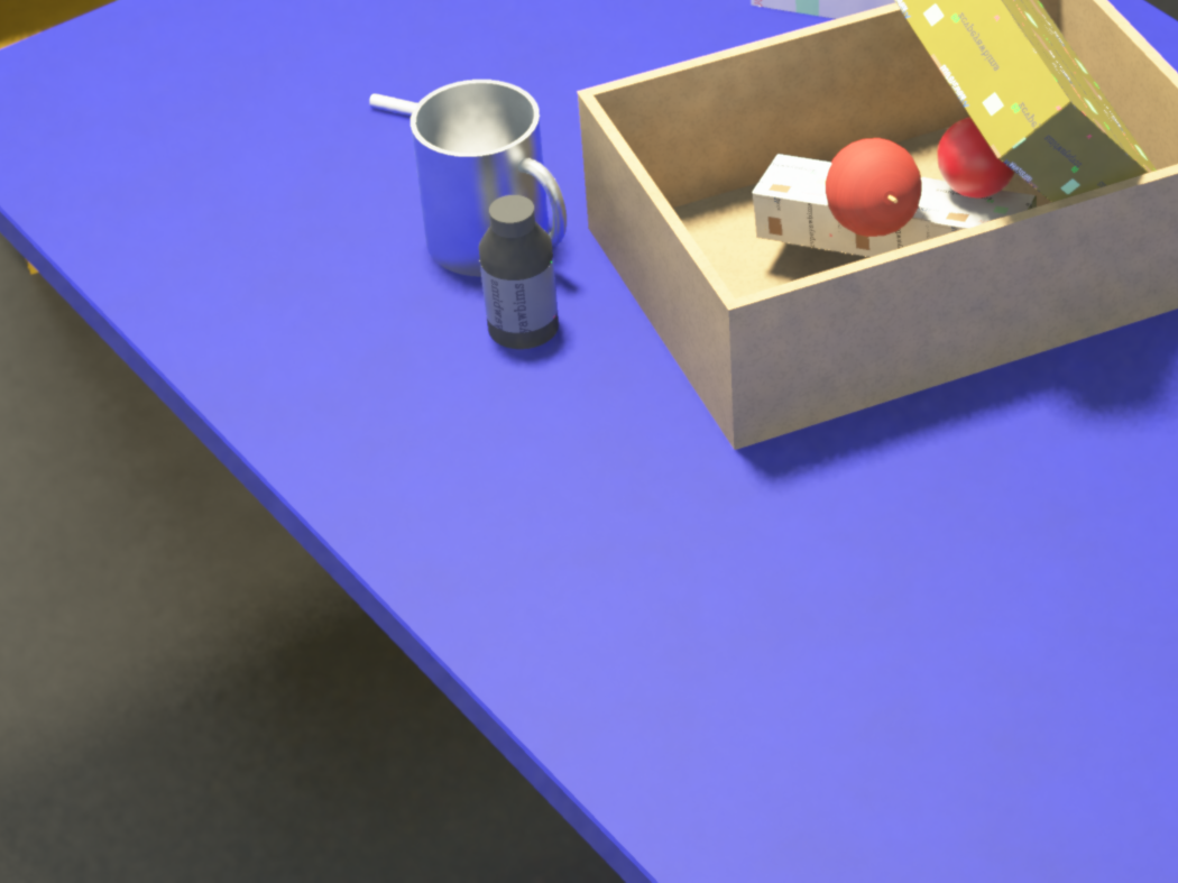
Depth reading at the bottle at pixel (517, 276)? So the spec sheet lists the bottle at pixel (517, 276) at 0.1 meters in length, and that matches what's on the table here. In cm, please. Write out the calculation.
Real size: about 10.0 cm, as given
Opposite edges: (510, 195), (525, 348)
Size in the image = sqrt((525 - 510)^2 + (348 - 195)^2) = 154 px
Focal length: about 2950 px
Depth = focal length * real size / size in the image = 2950 * 10.0 / 154 = 191.6 cm
